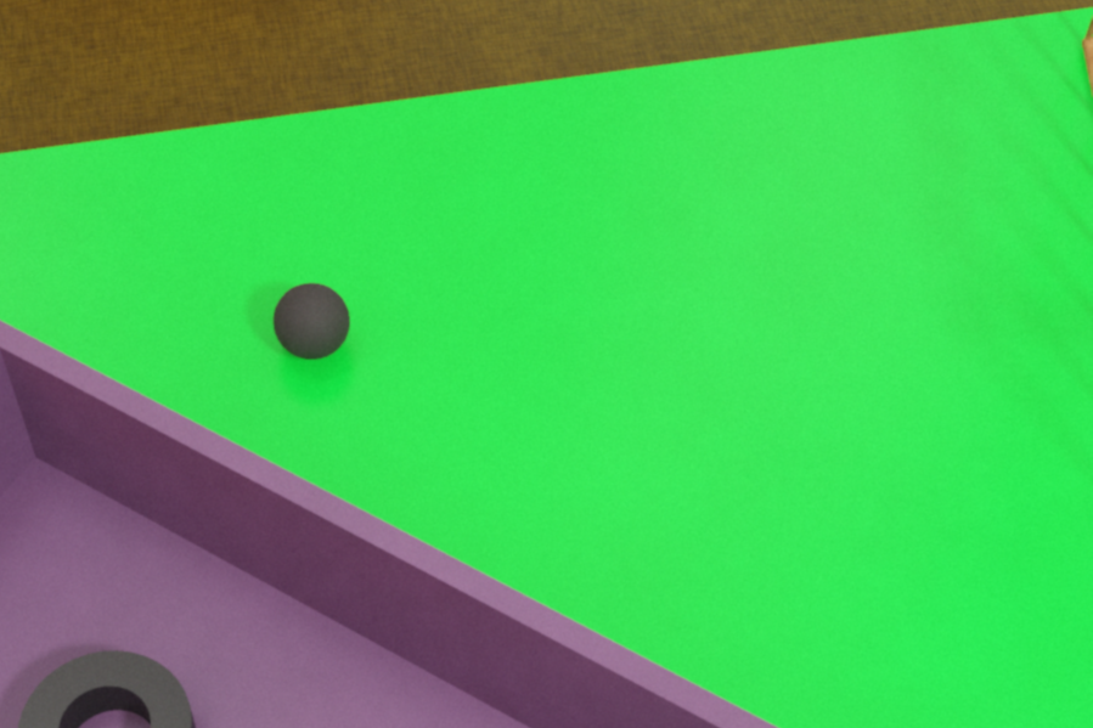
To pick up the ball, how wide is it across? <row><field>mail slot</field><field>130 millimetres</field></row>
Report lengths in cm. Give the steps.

Distance from the camera ~ 76.0 cm
Edge pixels: (272, 321), (349, 321)
Apparent size = 349 - 272 = 77 px
Focal length ~ 1890 px
Actual size = distance from the camera * apparent size / focal length = 76.0 * 77 / 1890 = 3.1 cm
